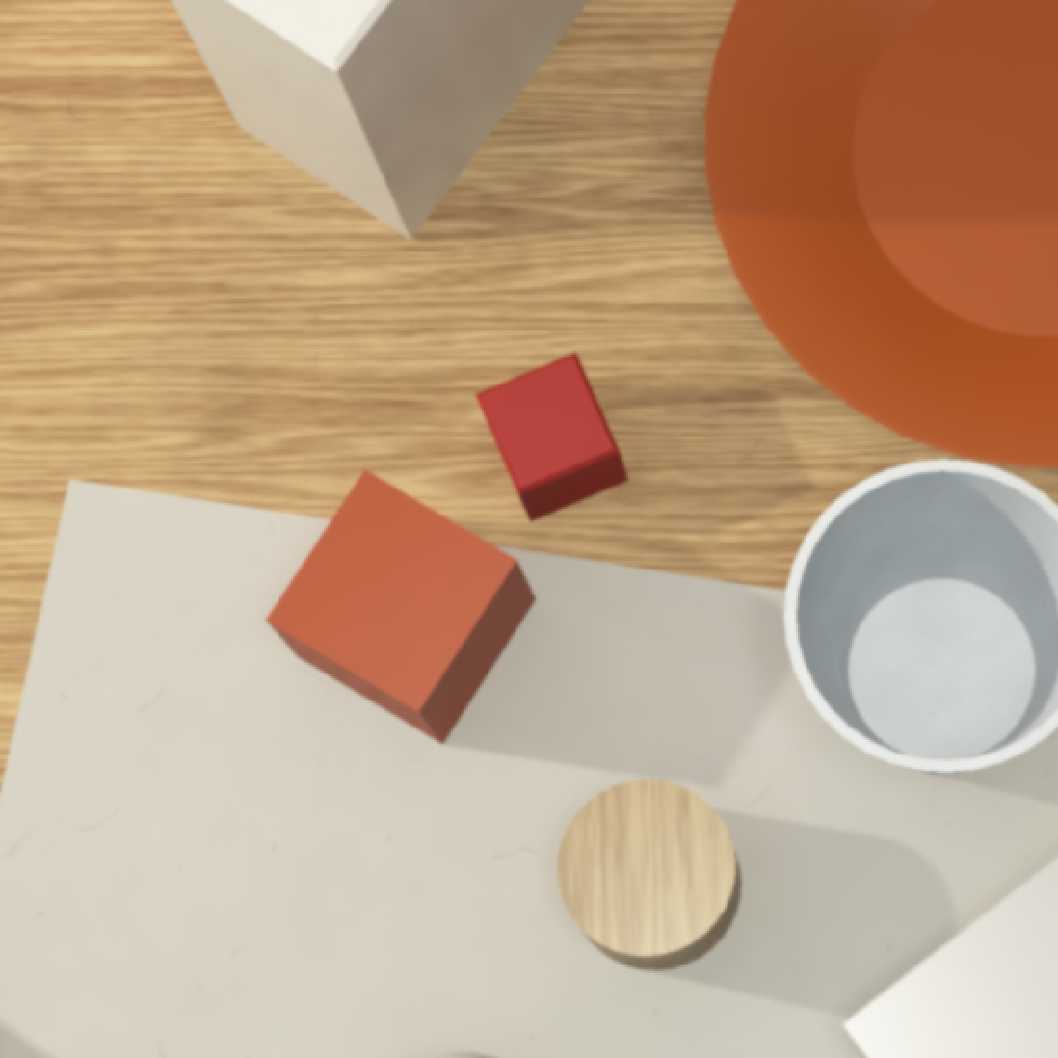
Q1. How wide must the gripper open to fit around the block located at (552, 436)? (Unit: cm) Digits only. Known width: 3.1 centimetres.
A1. 3.1

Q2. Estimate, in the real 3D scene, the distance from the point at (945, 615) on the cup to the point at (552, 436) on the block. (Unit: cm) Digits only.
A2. 12.8

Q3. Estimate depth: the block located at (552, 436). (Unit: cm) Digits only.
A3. 99.4

